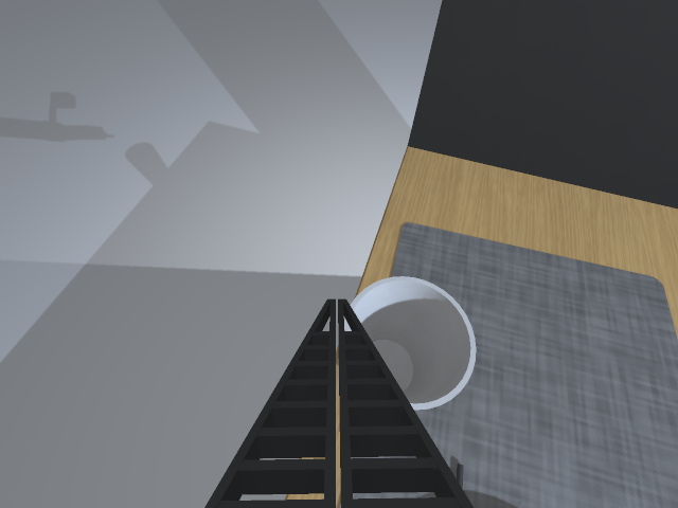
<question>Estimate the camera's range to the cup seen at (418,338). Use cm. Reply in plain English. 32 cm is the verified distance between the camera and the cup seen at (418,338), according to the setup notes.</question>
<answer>Along the camera's viewing axis, the cup seen at (418,338) is 32 cm out.</answer>
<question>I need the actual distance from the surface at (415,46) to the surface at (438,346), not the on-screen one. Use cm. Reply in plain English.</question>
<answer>Straight-line distance, the surface at (415,46) to the surface at (438,346): 299.5 cm.</answer>
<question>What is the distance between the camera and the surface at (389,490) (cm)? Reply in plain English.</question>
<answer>Along the camera's viewing axis, the surface at (389,490) is 9.1 cm out.</answer>
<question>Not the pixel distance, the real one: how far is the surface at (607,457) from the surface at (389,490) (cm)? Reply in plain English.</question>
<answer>As the crow flies, the surface at (607,457) to the surface at (389,490) is 36.7 cm.</answer>
